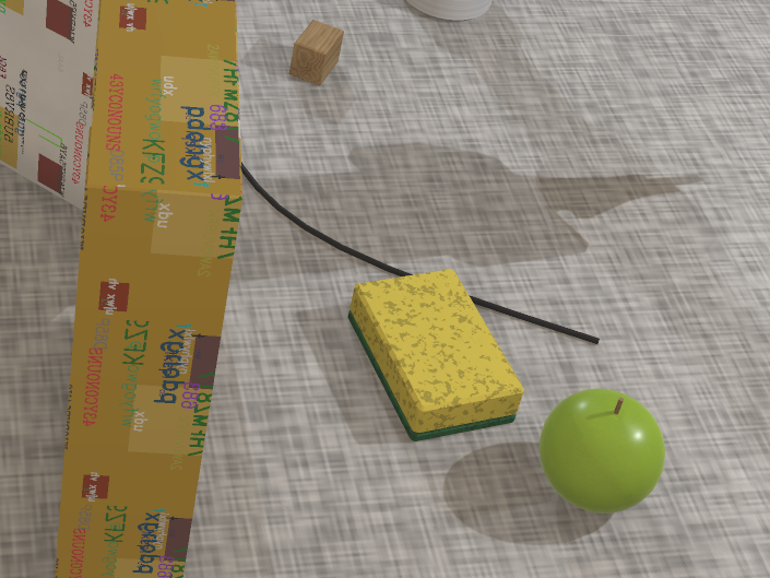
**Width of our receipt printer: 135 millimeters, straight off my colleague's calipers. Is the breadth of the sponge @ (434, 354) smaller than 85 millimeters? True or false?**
true

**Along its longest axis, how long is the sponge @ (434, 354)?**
approx. 99 millimeters

